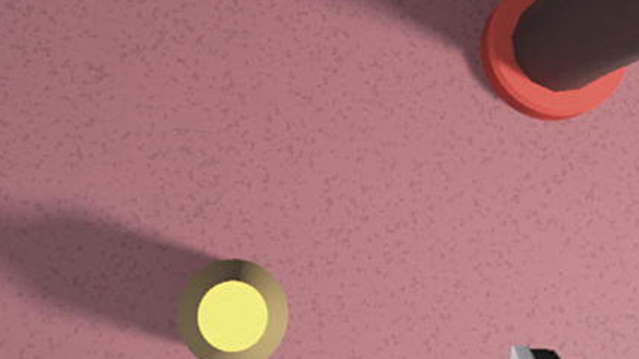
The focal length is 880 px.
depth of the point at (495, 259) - 54.2 centimetres.
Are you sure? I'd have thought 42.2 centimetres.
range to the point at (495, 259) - 54.2 centimetres.
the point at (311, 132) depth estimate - 54.1 centimetres.
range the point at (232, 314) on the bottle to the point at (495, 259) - 21.6 centimetres.
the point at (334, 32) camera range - 55.1 centimetres.
